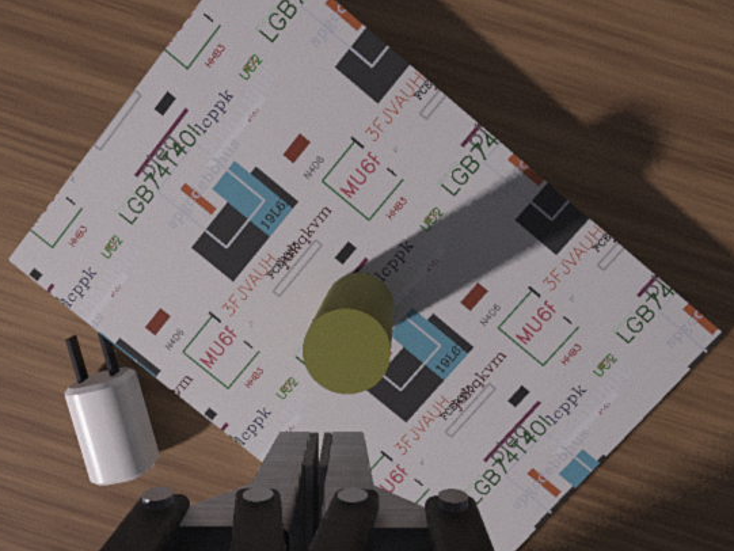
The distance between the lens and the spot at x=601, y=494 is 29 centimetres.
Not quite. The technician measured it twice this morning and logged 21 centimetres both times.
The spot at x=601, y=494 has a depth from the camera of 21 centimetres.
